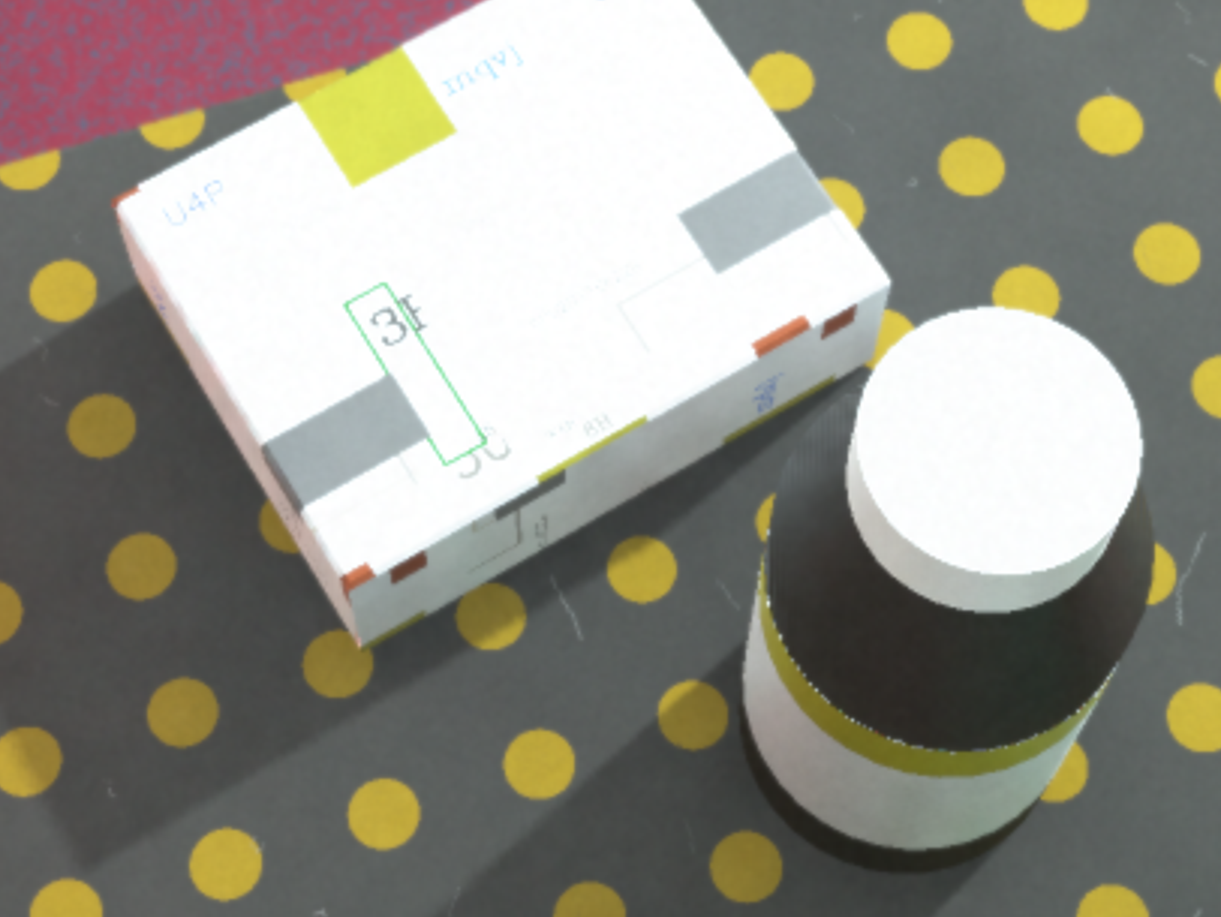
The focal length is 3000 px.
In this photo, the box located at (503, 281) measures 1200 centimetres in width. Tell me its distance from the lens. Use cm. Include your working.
1200 centimetres can't be right, so I'll go by the picture.
True size ≈ 8.7 cm
Opposite edges: (228, 431), (773, 117)
Size in the image = sqrt((773 - 228)^2 + (431 - 117)^2) = 629 px
Distance = focal length * true size / size in the image = 3000 * 8.7 / 629 = 41.5 cm
